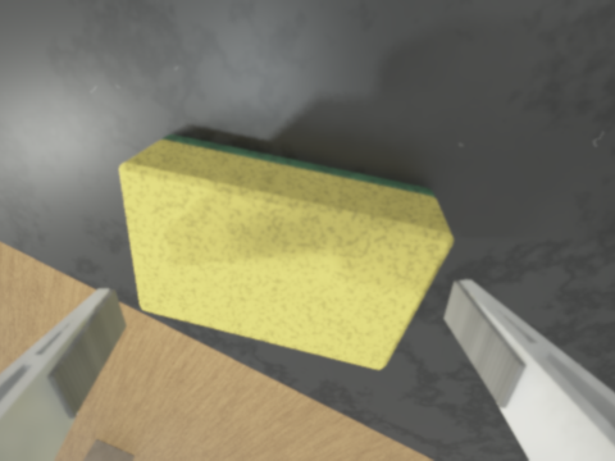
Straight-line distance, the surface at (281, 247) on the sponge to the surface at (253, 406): 1765 mm.
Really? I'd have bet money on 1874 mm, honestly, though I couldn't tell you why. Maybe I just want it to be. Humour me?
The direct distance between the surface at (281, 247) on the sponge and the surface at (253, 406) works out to 1765 mm.
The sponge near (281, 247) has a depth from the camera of 111 mm.
